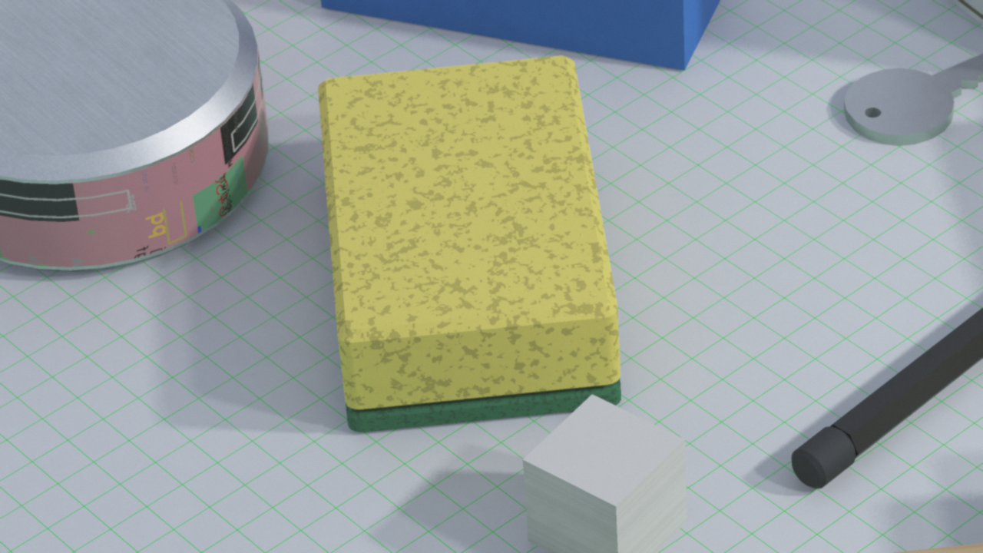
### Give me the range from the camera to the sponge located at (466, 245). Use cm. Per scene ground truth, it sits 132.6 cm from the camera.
Based on your figure, 132.6 cm.

